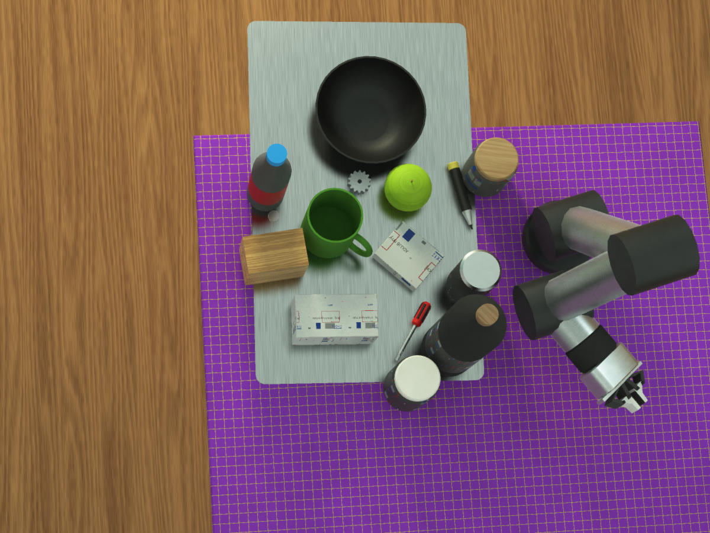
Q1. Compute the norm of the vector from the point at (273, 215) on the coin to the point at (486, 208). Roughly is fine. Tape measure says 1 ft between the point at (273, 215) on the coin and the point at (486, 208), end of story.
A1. Straight line: 1 ft.

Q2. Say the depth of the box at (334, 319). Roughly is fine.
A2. 7 ft.

